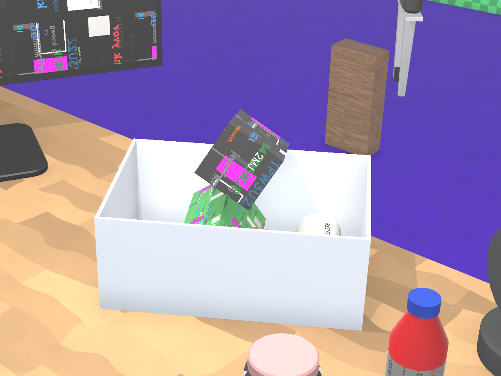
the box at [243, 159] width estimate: 7.3 centimetres.
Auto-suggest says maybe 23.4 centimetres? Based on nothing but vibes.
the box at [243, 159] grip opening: 7.3 centimetres.
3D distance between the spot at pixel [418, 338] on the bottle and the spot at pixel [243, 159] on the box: 30.2 centimetres.
